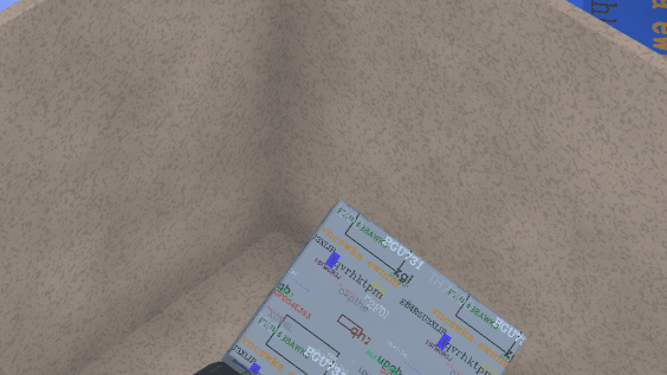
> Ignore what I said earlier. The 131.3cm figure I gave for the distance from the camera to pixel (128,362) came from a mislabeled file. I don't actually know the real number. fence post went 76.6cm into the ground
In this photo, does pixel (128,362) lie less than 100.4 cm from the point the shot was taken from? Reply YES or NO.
YES.
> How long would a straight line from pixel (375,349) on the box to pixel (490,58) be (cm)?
12.2
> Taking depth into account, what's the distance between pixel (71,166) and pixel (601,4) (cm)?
40.2
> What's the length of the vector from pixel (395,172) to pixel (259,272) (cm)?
10.5
